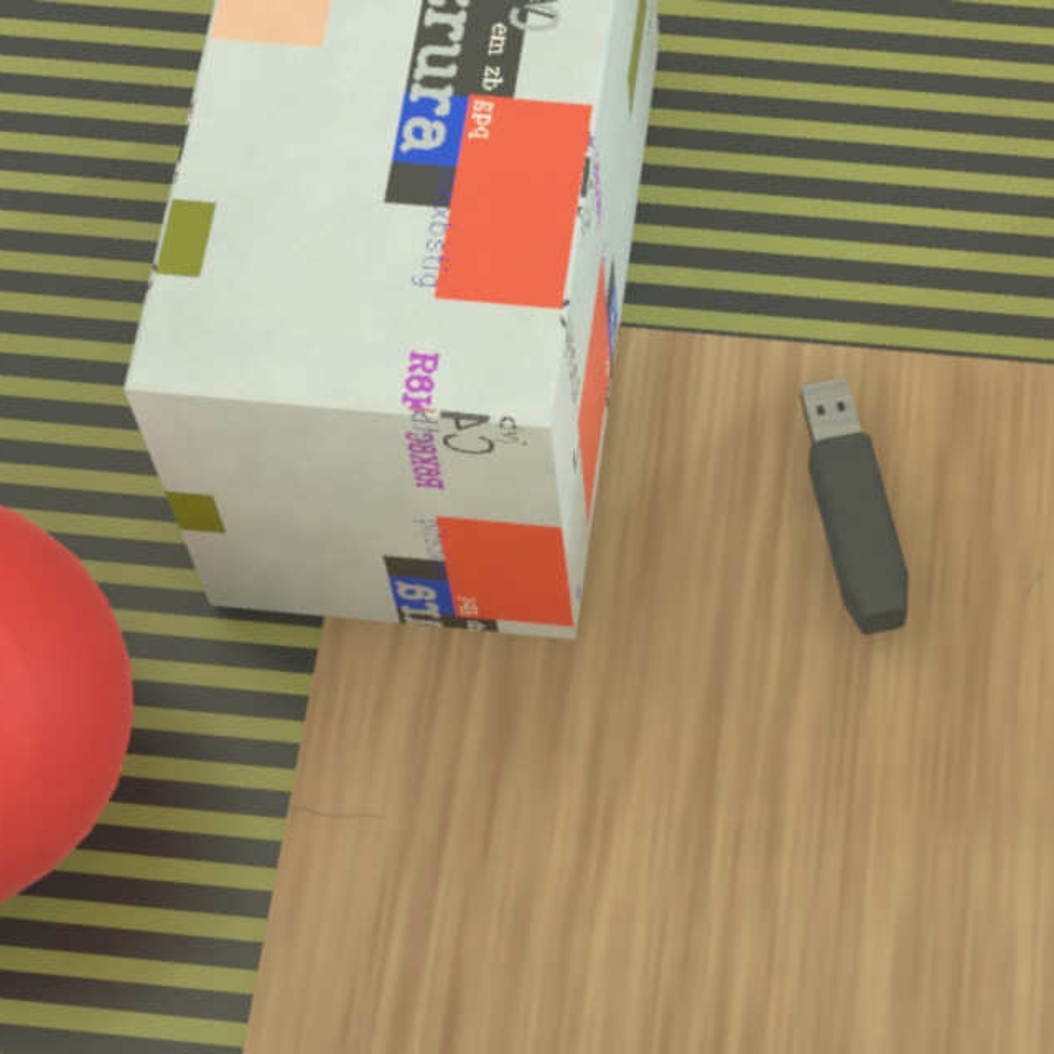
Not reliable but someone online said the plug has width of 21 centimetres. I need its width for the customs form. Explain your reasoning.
Distance from the camera ≈ 44.0 cm
Edge pixels: (821, 513), (886, 496)
Span in the image = √((886 − 821)² + (513 − 496)²) = 67 px
Focal length ≈ 2670 px
Real span = distance from the camera × span in the image / focal length = 44.0 × 67 / 2670 = 1.1 cm
